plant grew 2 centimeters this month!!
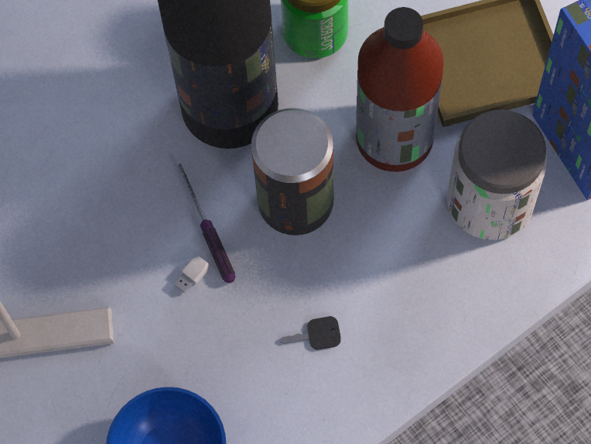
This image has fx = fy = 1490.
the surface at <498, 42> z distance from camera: 136 centimeters
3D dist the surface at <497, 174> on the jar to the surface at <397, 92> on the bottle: 10.3 centimeters
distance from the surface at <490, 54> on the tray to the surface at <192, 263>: 33.4 centimeters
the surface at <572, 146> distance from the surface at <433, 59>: 17 centimeters
